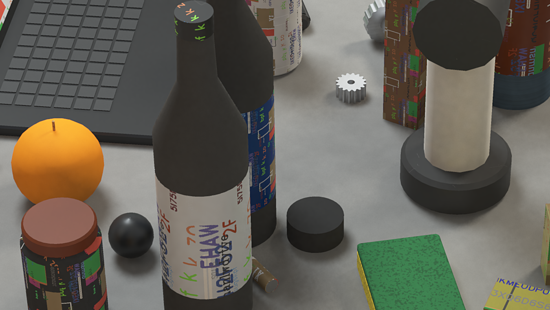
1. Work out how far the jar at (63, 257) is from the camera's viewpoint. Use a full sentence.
The z-distance from the camera to the jar at (63, 257) is 1.64 m.
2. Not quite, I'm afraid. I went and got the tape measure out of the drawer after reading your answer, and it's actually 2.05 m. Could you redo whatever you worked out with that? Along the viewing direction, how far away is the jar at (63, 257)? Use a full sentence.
In camera coordinates, the jar at (63, 257) has a depth of 2.05 m.
